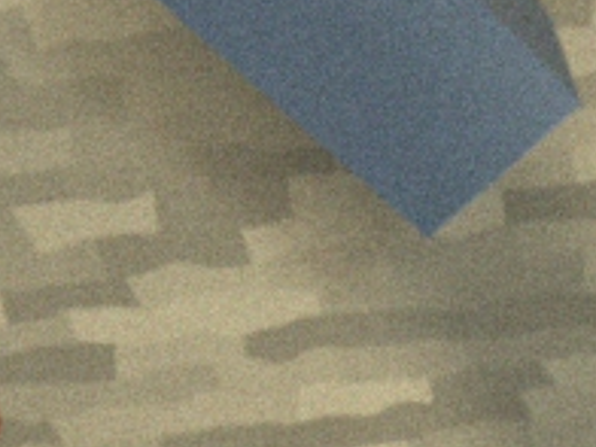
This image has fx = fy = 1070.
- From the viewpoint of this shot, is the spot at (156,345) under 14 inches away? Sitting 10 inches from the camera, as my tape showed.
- Yep
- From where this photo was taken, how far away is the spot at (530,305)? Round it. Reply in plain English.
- 9 inches.
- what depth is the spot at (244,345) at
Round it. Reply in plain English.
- 10 inches from the camera.
